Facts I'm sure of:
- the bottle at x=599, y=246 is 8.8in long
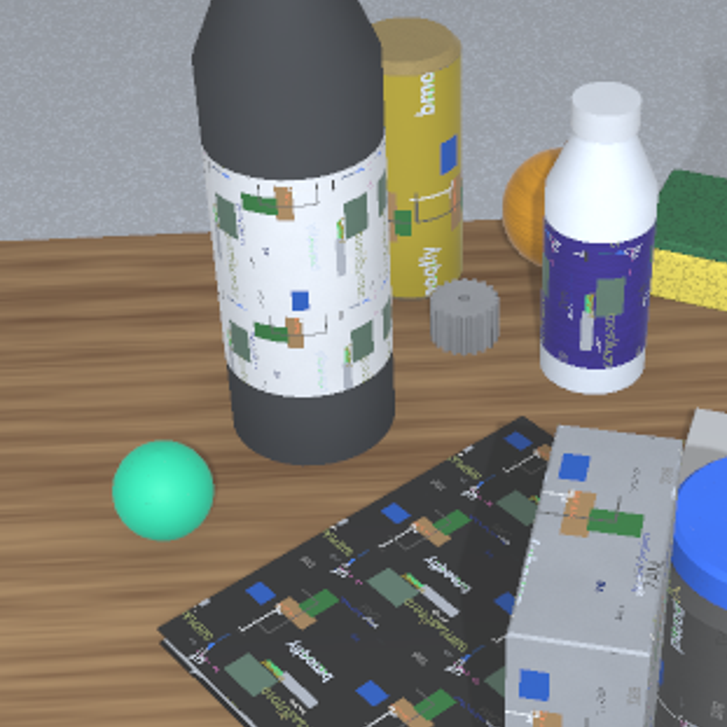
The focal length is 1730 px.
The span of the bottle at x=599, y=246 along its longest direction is 8.8in.
